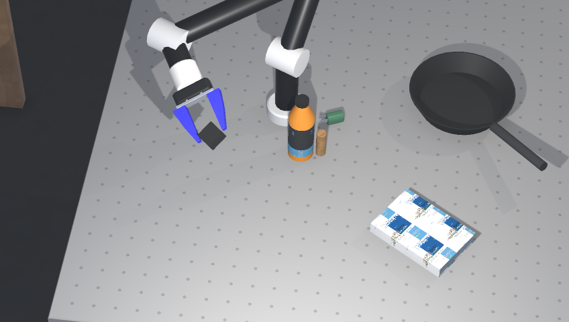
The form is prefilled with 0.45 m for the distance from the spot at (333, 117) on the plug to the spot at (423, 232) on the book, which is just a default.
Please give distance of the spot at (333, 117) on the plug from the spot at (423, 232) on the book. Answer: ~0.37 m
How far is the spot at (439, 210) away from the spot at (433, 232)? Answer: ~0.06 m
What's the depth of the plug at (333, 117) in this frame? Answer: ~3.39 m
